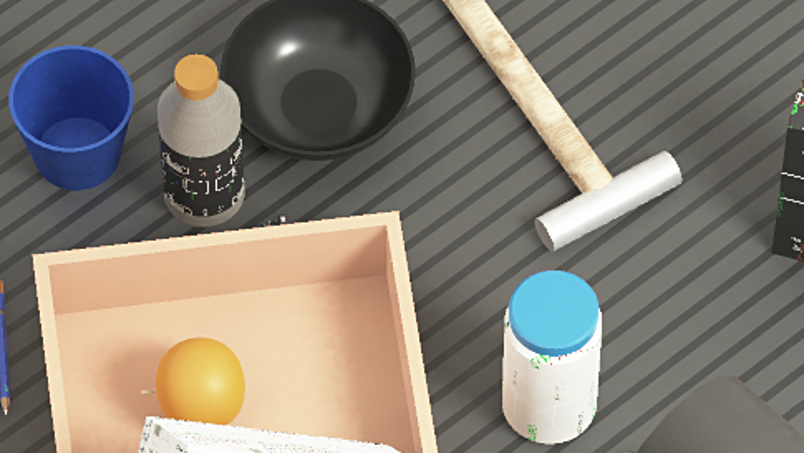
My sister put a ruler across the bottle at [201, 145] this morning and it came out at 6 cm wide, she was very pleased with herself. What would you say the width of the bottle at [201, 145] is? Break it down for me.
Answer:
Physical size ≈ 6.0 cm (from the question)
No estimate is needed, so the answer is 6.0 cm.
